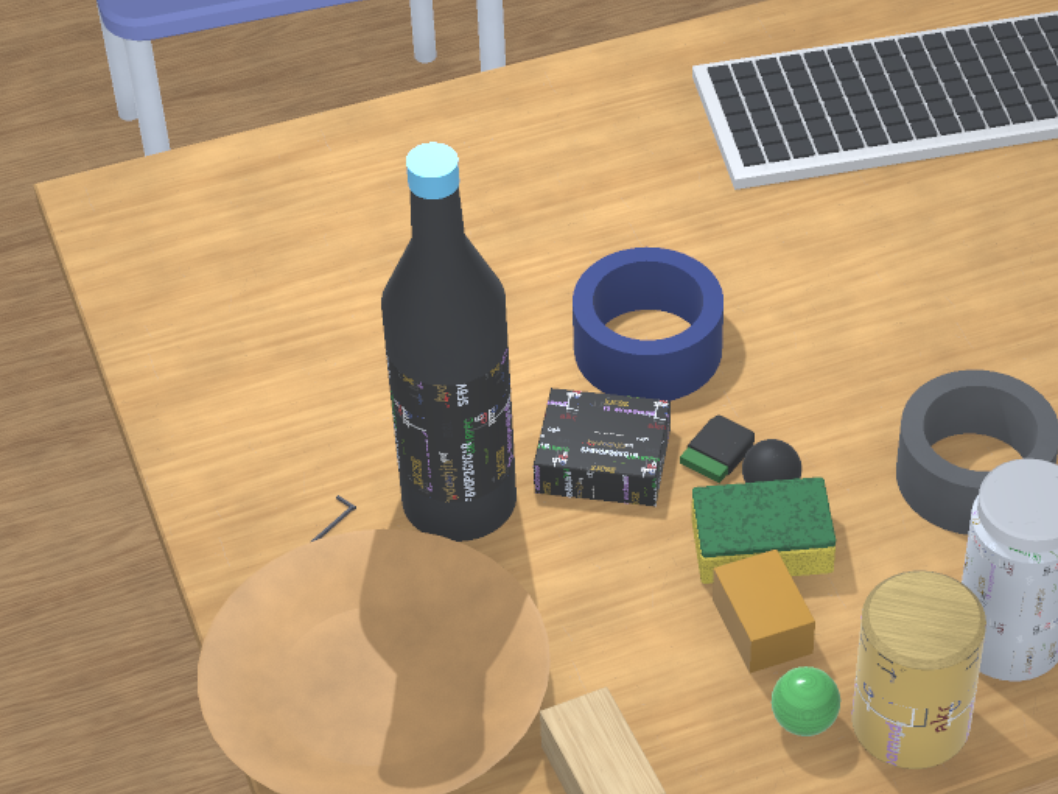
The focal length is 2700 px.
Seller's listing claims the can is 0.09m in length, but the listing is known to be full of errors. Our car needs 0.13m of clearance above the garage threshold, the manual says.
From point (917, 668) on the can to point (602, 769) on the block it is 0.2m.
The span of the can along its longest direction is 0.13m.
